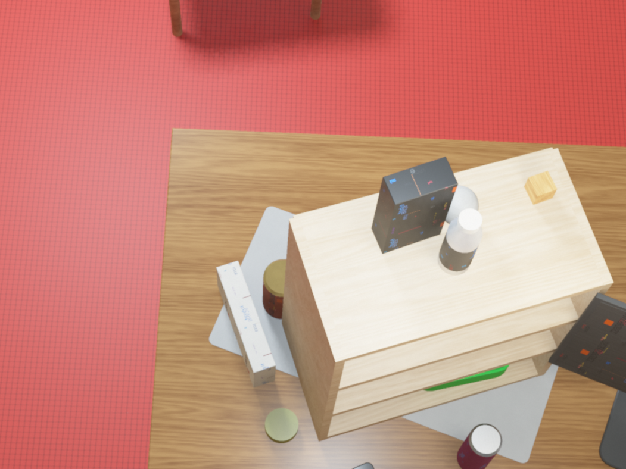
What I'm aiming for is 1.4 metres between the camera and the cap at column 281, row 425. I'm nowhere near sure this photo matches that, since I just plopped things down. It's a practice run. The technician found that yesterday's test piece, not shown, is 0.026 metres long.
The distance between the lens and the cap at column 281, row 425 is 2.1 metres.
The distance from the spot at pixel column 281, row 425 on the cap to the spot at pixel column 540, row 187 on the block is 0.6 metres.
